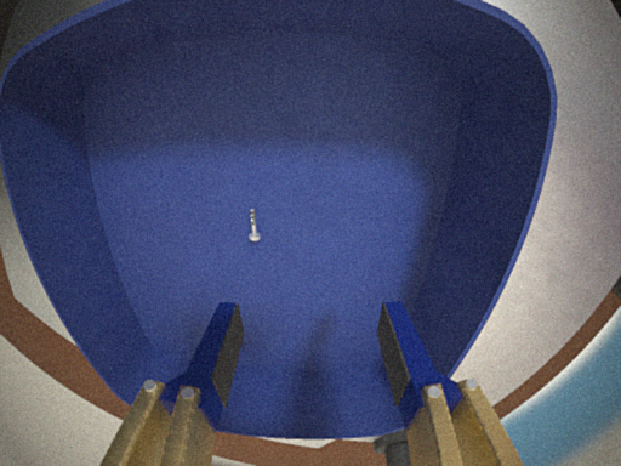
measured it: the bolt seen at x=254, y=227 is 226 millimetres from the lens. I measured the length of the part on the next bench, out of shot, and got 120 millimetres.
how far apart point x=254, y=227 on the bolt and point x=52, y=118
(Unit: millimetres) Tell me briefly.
Straight line: 214 millimetres.
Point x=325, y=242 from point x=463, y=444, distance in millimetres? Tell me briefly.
191 millimetres
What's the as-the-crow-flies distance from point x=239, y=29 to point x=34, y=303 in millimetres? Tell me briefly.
It comes to 585 millimetres.
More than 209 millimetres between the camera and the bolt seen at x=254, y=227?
yes
